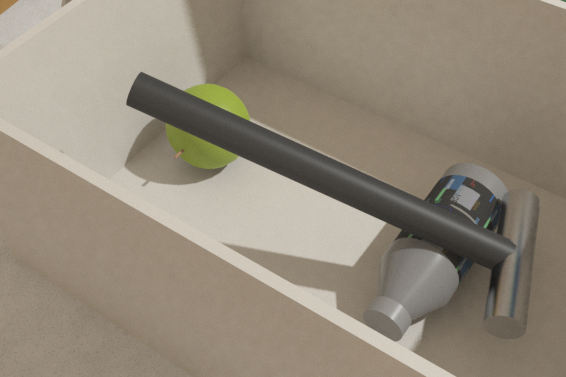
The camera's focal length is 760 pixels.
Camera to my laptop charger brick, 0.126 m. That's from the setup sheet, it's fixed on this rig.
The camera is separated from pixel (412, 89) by 0.643 m.
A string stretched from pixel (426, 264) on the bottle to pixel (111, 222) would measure 0.213 m.
